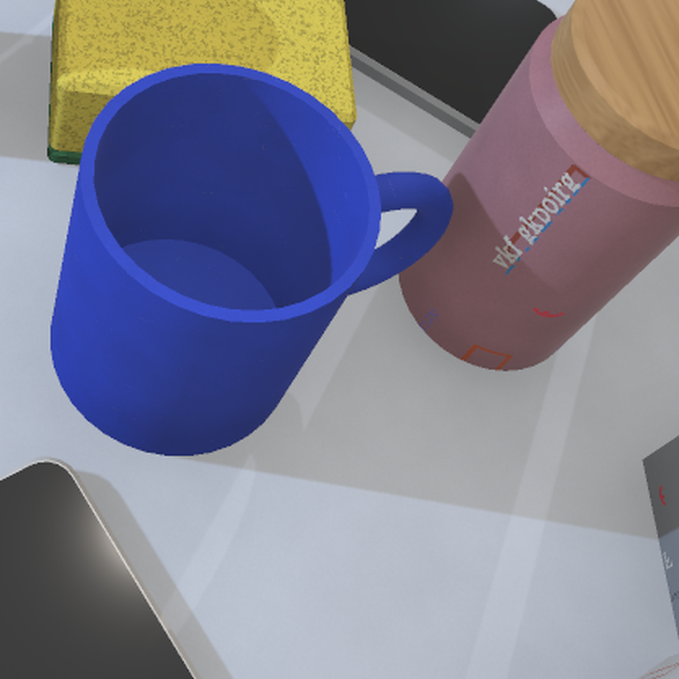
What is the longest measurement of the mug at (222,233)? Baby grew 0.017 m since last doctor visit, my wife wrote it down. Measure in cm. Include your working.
Depth ≈ 29.8 cm
Edge pixels: (64, 388), (331, 111)
Apparent size = √((331 - 64)² + (388 - 111)²) = 385 px
Focal length ≈ 1140 px
True size = depth × apparent size / focal length = 29.8 × 385 / 1140 = 10.1 cm
